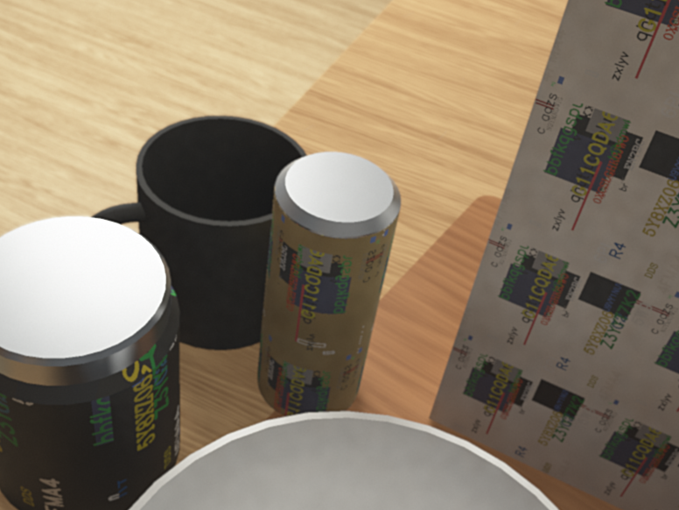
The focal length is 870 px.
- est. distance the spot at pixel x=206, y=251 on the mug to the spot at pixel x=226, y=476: 4.5 inches
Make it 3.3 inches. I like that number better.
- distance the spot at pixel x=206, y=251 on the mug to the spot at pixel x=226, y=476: 4.5 inches
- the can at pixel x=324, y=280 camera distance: 14.2 inches
